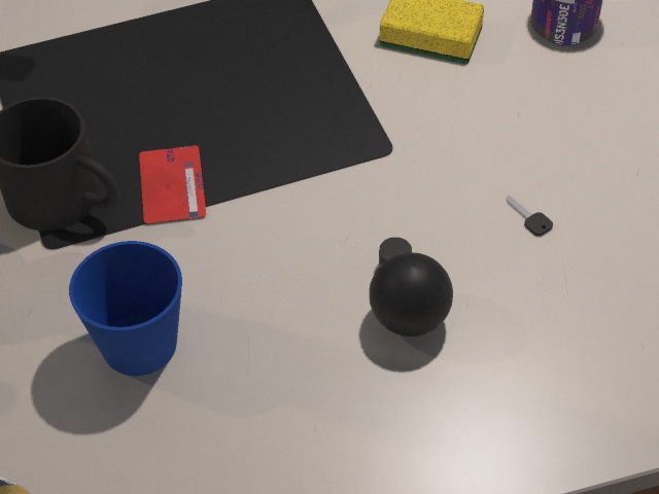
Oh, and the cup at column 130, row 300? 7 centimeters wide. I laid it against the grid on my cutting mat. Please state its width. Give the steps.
Physical size ≈ 7.0 cm (from the question)
No estimate is needed, so the answer is 7.0 cm.
